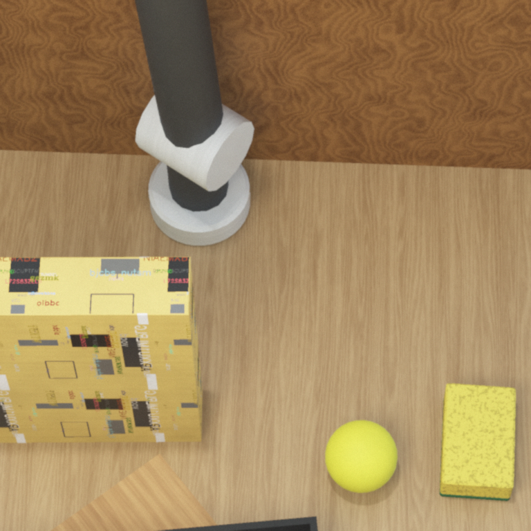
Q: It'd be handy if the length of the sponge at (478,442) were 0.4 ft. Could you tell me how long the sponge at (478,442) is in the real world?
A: 0.3 ft
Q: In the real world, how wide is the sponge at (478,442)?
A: 0.2 ft
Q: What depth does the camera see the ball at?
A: 5.7 ft
